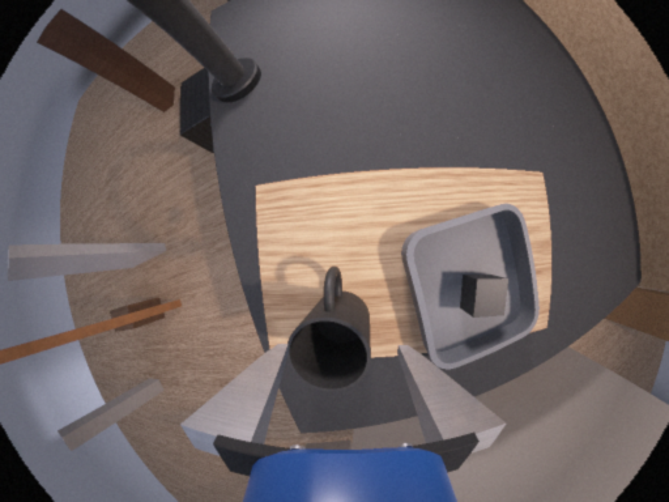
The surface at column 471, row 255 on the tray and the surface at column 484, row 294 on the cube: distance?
Approx. 61 mm
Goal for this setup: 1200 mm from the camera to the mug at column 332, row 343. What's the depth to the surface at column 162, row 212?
Approx. 1412 mm
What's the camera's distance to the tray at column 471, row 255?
Approx. 264 mm
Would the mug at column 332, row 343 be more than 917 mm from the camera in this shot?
No
